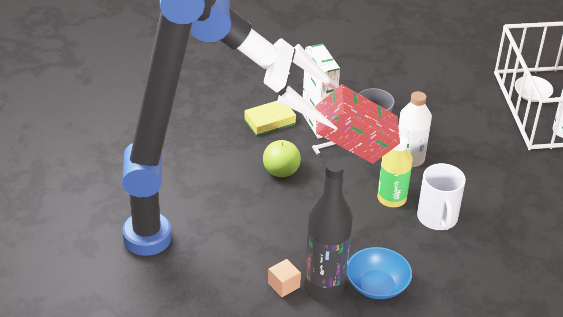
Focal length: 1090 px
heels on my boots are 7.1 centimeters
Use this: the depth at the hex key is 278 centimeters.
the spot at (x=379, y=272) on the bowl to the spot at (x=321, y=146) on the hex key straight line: 44 centimeters
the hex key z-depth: 278 centimeters
